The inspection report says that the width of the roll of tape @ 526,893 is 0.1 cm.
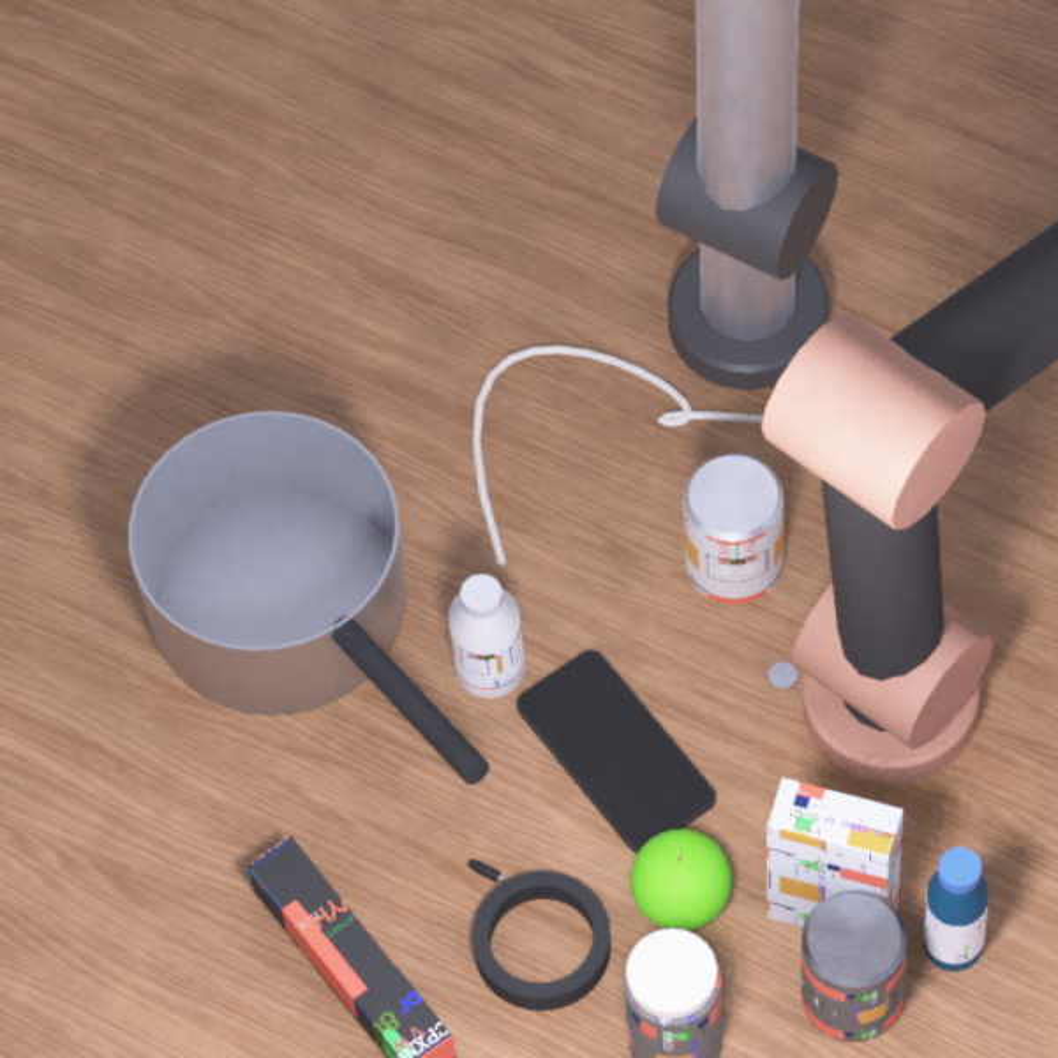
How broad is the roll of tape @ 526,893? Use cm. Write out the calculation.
0.1 cm can't be right, so I'll go by the picture.
Depth ≈ 337.8 cm
Edges: (473, 940), (609, 940)
Size in pixels = 609 − 473 = 136 px
Focal length ≈ 4670 px
Physical size = depth × size in pixels ÷ focal length = 337.8 × 136 ÷ 4670 = 9.8 cm
